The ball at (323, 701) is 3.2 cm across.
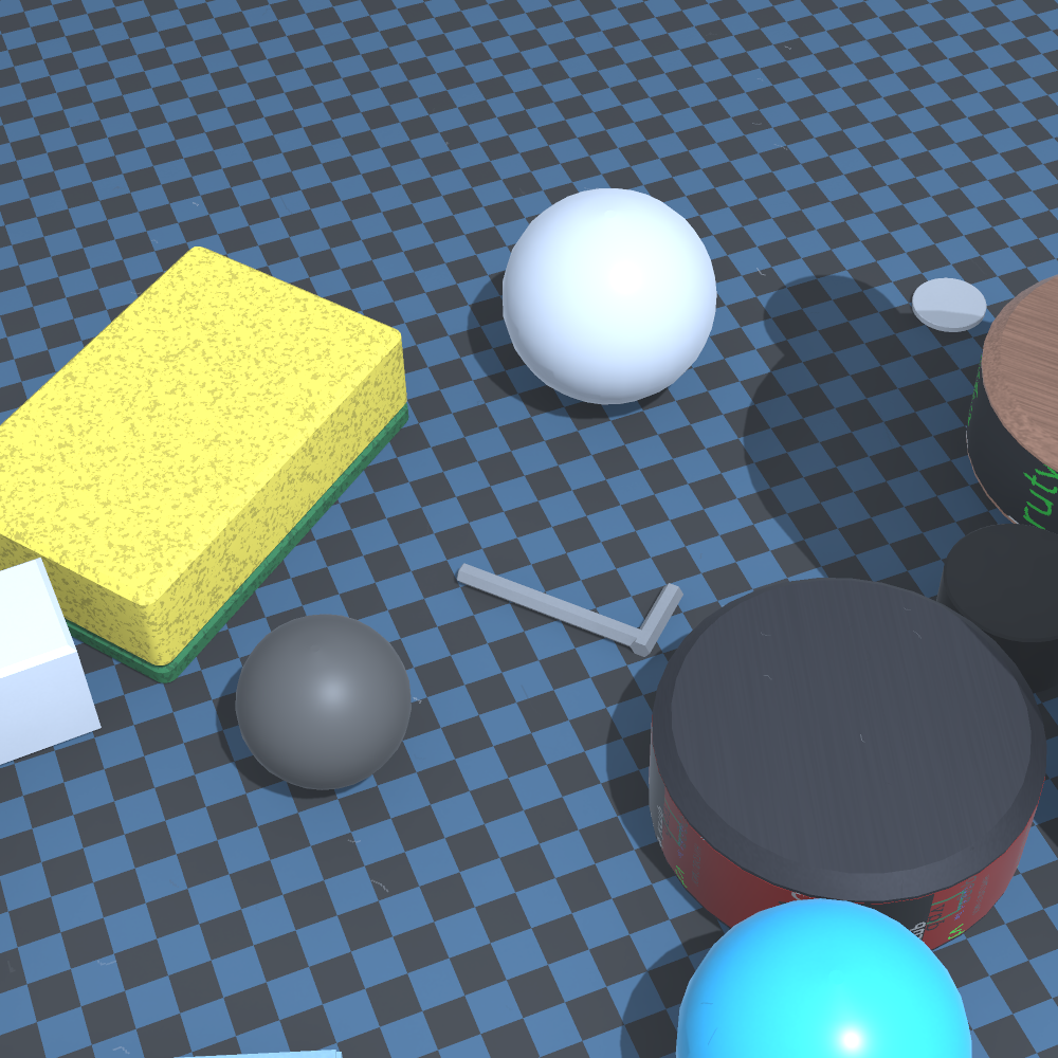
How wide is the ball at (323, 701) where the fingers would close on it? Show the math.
Real span = 3.2 cm (your figure)
No estimate is needed, so the answer is 3.2 cm.
